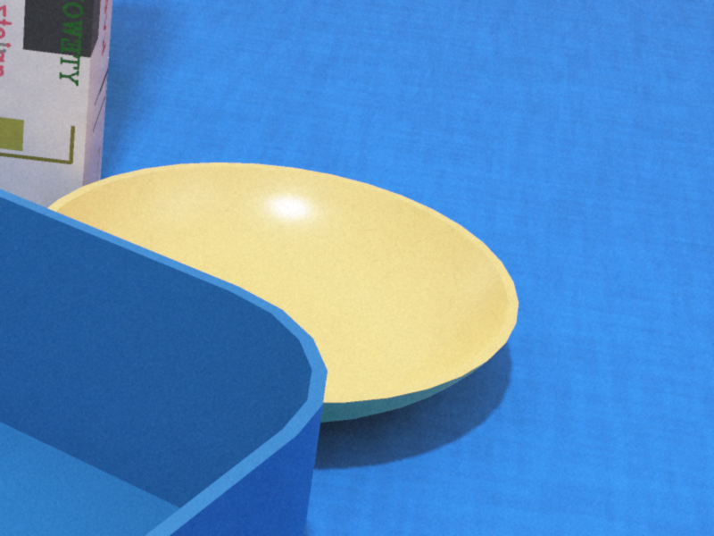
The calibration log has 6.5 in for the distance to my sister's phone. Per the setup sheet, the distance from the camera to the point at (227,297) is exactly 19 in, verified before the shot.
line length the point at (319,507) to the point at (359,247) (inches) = 6.1
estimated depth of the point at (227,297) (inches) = 19
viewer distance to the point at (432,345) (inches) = 24.3
